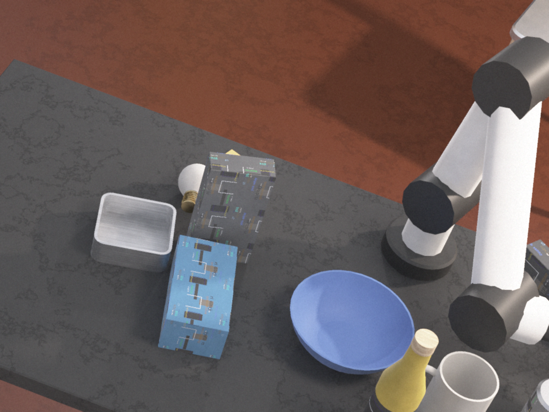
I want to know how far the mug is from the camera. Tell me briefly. Along the camera's viewing axis, the mug is 165 cm out.
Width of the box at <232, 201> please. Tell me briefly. The width across the box at <232, 201> works out to 10 cm.
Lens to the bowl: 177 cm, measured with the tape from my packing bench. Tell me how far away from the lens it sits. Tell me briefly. The z-distance from the camera to the bowl is 177 cm.
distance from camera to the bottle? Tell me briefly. In camera coordinates, the bottle has a depth of 149 cm.
